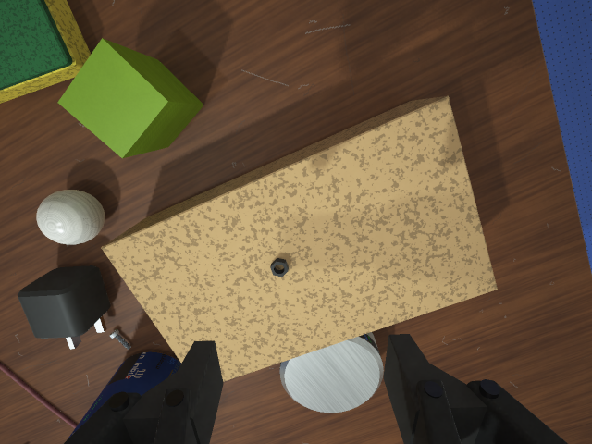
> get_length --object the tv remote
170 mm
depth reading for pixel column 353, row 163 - 168 mm
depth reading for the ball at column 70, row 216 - 205 mm
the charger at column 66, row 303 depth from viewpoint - 220 mm
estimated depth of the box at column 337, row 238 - 183 mm
